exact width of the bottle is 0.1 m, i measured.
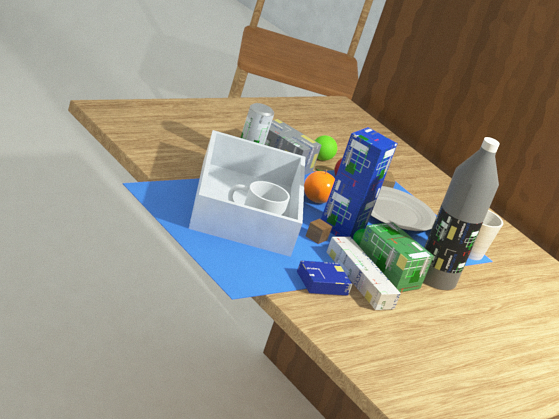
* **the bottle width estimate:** 0.1 m
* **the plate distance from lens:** 3.1 m
